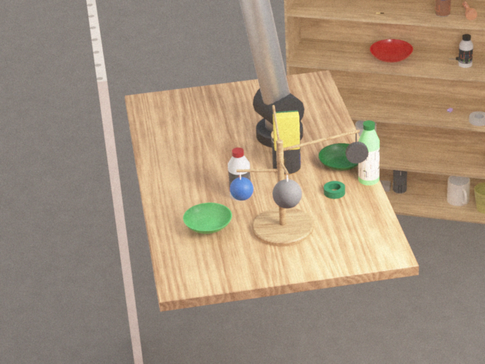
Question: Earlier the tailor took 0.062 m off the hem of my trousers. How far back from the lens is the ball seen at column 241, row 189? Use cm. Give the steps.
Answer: Real size ≈ 5.5 cm
Endpoints: (233, 197), (249, 180)
Size in the image = √((249 - 233)² + (197 - 180)²) = 23 px
Focal length ≈ 1260 px
Depth = focal length × real size / size in the image = 1260 × 5.5 / 23 = 301.3 cm
